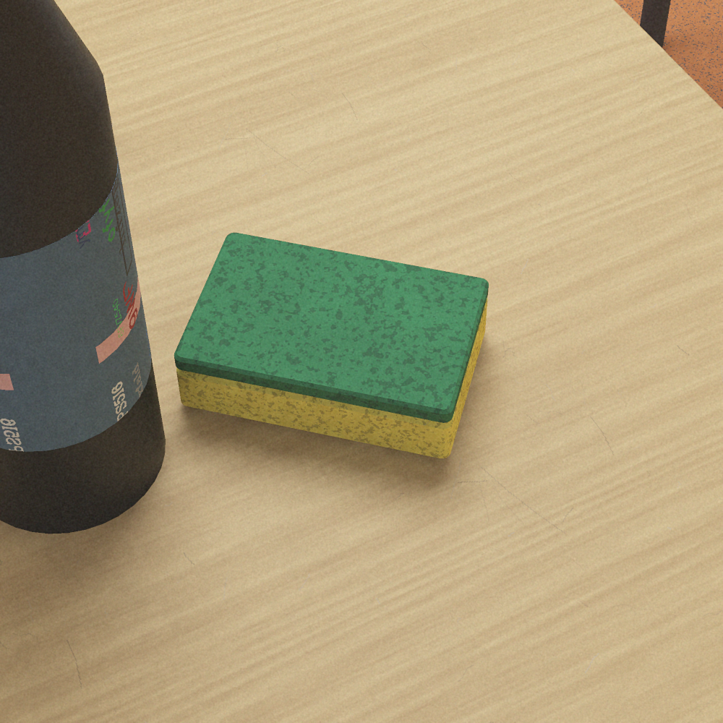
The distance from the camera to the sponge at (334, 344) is 48cm.
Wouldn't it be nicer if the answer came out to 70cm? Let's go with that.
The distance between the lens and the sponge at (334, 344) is 48cm.
